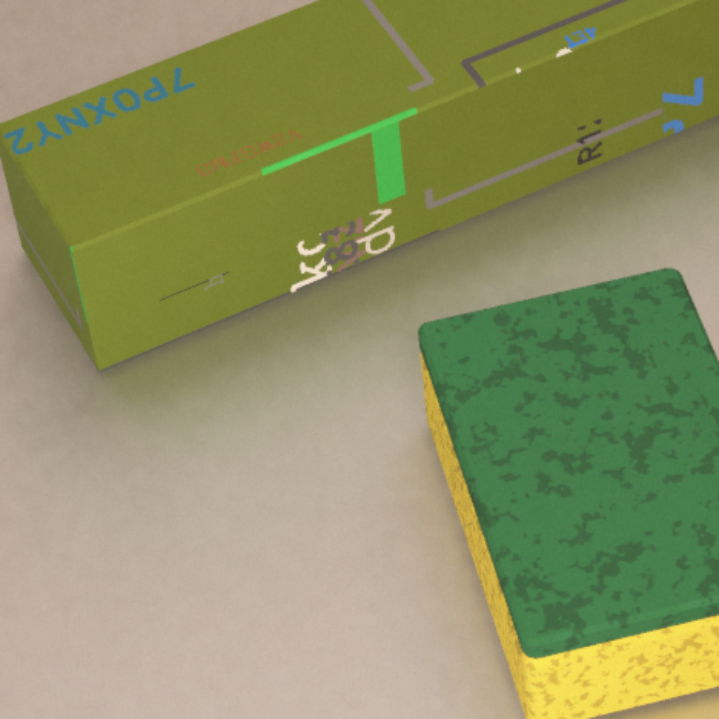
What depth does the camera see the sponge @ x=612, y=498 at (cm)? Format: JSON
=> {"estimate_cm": 58.2}
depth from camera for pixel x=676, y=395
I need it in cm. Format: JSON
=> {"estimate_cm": 59.9}
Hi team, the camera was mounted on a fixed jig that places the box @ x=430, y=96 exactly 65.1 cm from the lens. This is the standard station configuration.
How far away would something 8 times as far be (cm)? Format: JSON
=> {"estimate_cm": 520.8}
